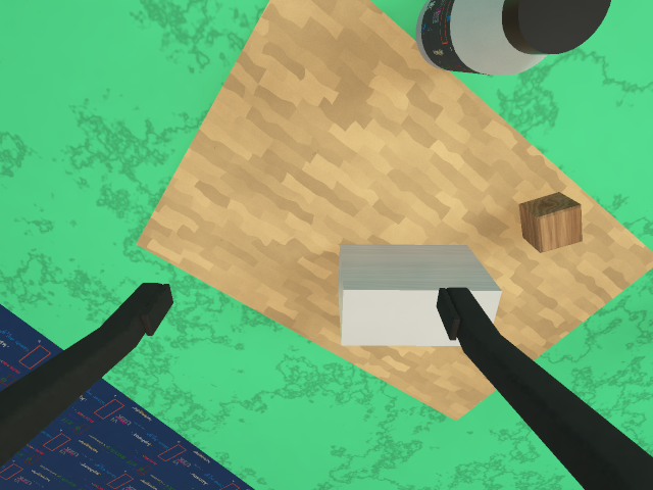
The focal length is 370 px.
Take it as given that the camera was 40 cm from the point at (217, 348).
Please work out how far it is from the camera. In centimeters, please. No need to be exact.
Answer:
40
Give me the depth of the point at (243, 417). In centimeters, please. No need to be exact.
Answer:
45
